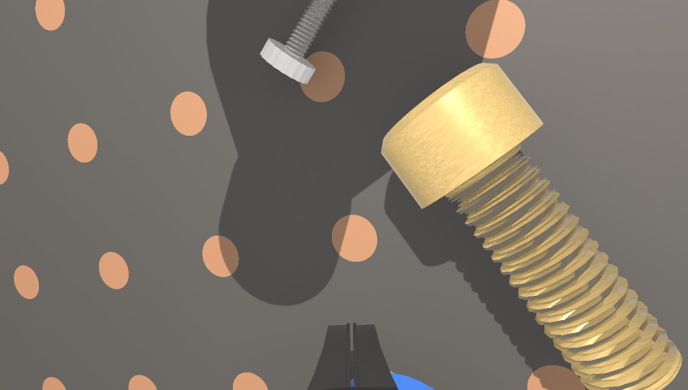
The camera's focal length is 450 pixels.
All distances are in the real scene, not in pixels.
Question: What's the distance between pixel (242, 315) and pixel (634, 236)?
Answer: Around 0.111 metres

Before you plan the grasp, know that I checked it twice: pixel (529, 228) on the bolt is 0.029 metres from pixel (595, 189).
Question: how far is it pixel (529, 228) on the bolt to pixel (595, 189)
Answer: 0.029 metres

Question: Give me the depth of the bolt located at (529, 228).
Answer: Around 0.091 metres

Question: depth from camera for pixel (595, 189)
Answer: Around 0.108 metres

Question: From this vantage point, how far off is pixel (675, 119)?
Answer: Around 0.1 metres

